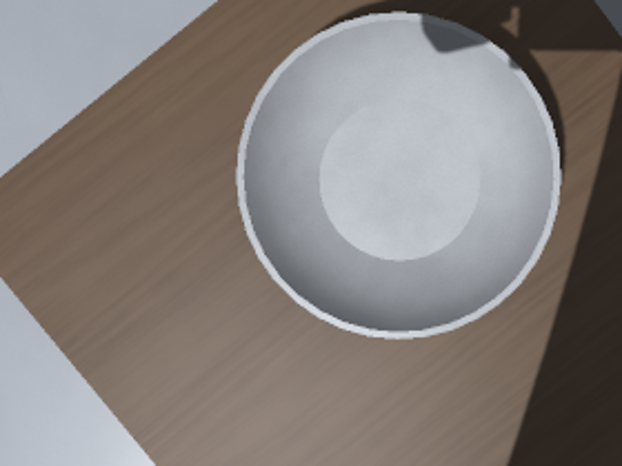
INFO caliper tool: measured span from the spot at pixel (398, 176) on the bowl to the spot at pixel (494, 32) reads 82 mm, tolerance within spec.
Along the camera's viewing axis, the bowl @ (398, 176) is 444 mm out.
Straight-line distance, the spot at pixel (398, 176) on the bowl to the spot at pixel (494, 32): 82 mm.
